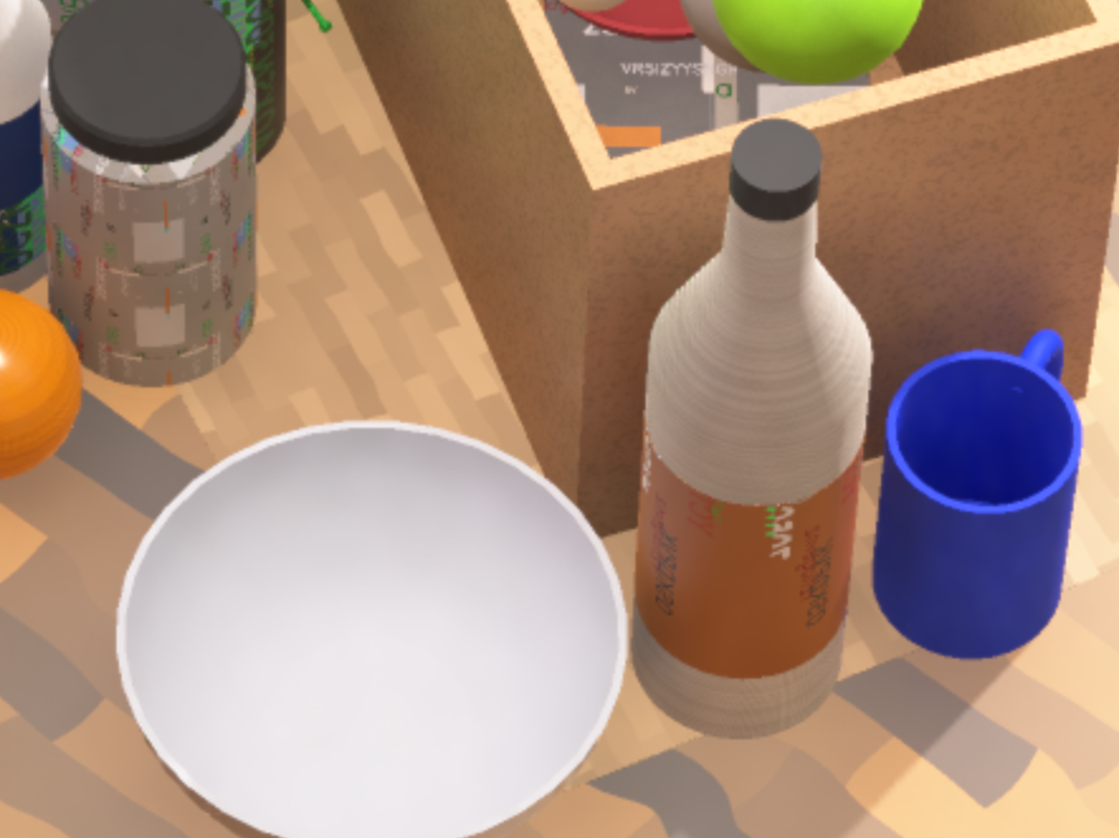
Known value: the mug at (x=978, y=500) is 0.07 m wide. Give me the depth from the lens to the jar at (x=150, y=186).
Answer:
~3.02 m.
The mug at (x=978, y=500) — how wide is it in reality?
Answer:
0.07 m.
